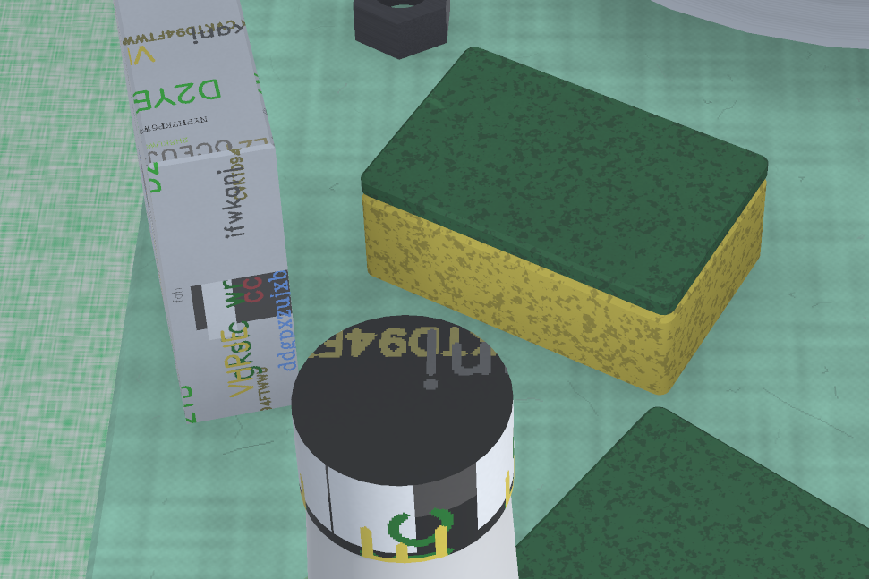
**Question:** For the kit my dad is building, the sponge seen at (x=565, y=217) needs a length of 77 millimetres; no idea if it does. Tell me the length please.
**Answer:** 95 millimetres

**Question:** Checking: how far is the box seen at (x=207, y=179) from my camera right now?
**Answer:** 596 millimetres

